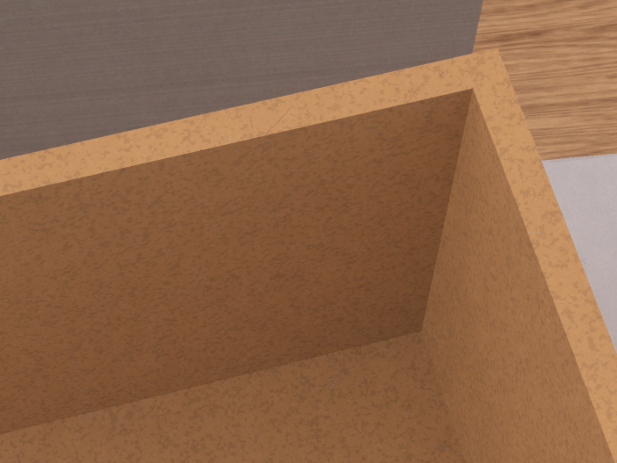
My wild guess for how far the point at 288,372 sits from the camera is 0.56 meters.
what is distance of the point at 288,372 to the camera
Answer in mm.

Its depth is about 519 mm.

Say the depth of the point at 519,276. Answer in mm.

I'd say 421 mm.

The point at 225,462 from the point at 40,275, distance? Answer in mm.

Estimated: 90 mm.

